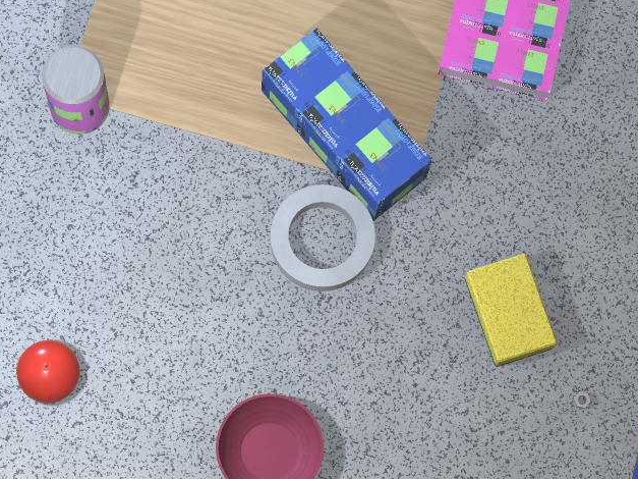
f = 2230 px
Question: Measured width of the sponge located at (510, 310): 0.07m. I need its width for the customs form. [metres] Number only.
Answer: 0.07

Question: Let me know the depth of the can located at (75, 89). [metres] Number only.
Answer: 2.31

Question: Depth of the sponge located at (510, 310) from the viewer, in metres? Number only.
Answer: 2.37

